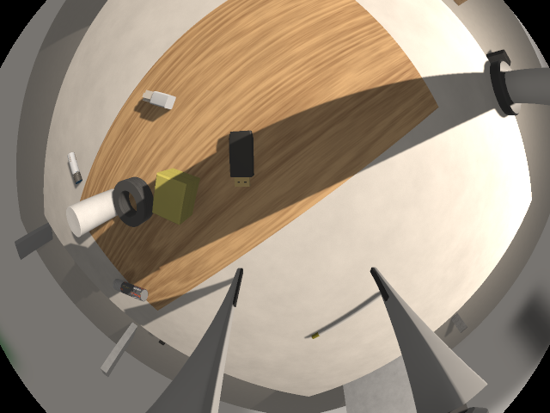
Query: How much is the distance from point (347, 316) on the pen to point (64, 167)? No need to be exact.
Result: 52 centimetres.
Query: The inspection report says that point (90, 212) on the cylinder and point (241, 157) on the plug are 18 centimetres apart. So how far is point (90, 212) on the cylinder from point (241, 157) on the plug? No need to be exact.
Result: 18 centimetres.
